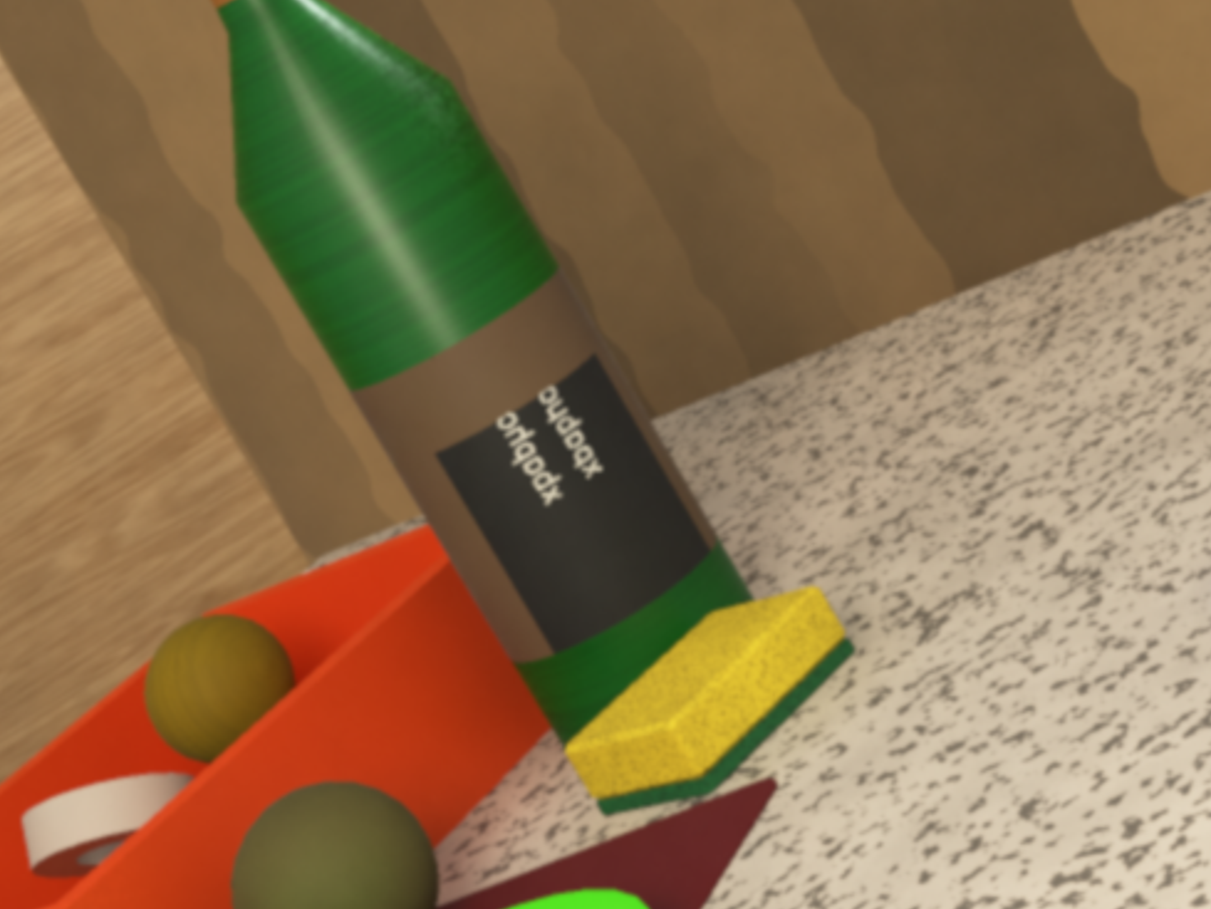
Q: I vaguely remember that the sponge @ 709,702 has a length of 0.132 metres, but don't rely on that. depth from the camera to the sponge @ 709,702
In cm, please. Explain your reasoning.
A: Physical size ~ 10.3 cm
Opposite edges: (599, 806), (825, 598)
Size in the image = sqrt((825 - 599)**2 + (806 - 598)**2) = 307 px
Focal length ~ 3230 px
Depth = focal length * physical size / size in the image = 3230 * 10.3 / 307 = 108.4 cm
